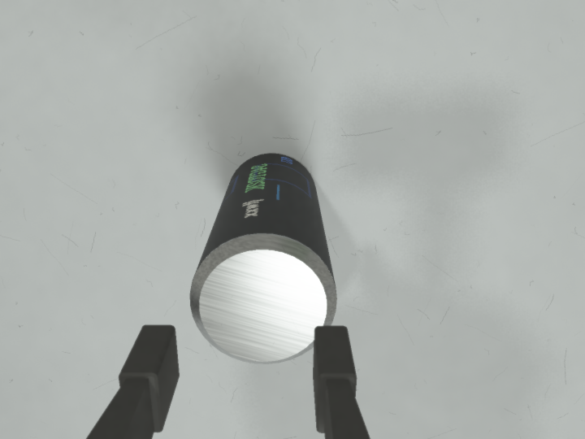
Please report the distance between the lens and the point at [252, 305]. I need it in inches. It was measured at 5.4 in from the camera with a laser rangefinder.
5.4 in from the camera.
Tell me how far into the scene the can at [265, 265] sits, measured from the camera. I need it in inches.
The depth is 5.2 in.
